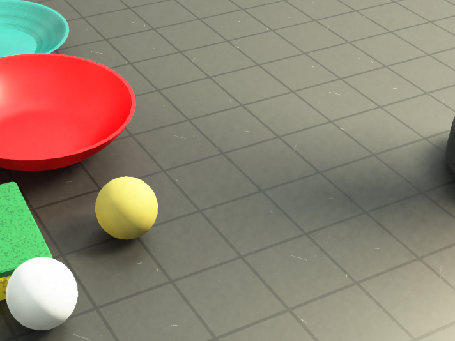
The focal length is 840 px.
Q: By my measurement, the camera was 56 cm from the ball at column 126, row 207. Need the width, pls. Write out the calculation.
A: Distance = 56.0 cm, as given
Edges: (95, 208), (157, 208)
Apparent size = 157 - 95 = 62 px
Real size = distance * apparent size / focal length = 56.0 * 62 / 840 = 4.1 cm
